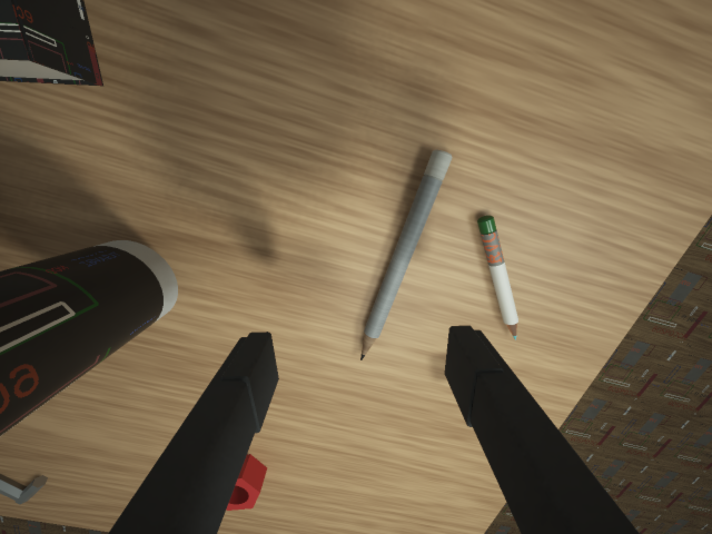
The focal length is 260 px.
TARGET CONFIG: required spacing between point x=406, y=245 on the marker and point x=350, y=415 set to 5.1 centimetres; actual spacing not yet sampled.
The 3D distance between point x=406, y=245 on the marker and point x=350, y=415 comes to 15.5 centimetres.
